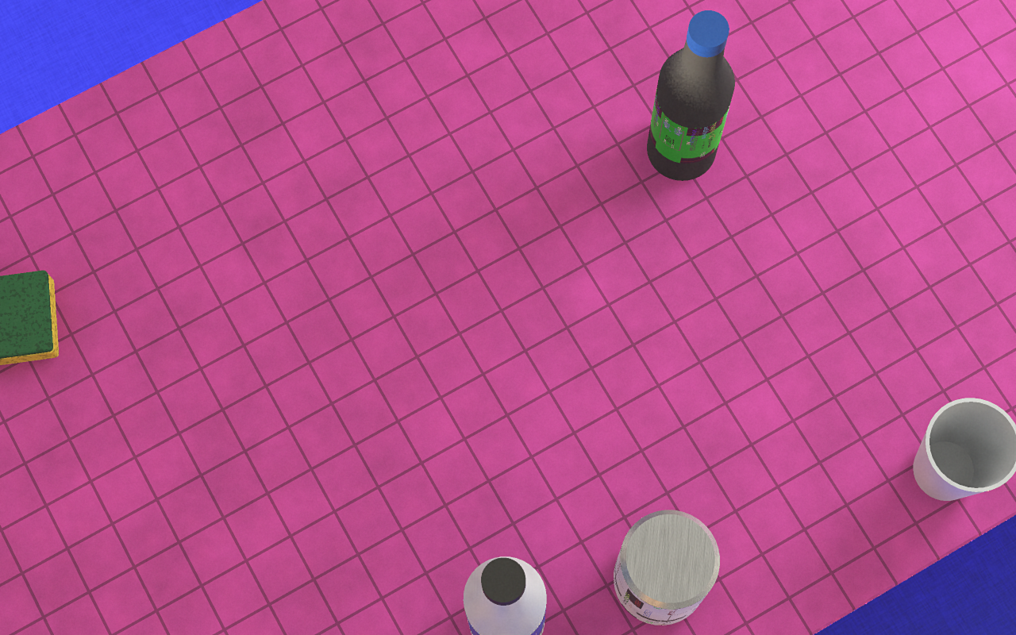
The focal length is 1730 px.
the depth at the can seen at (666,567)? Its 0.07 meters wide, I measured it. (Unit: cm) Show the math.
Real size ~ 7.0 cm (your figure)
Edges: (620, 551), (713, 584)
Size in pixels = sqrt((713 - 620)**2 + (584 - 551)**2) = 99 px
Distance from the camera = focal length * real size / size in pixels = 1730 * 7.0 / 99 = 122.3 cm
